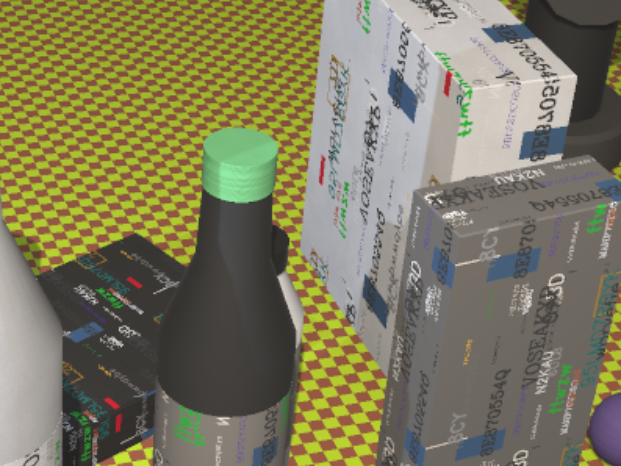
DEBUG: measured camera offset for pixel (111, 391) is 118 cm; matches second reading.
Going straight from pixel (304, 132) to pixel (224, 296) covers 62 cm.
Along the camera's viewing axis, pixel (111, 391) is 118 cm out.
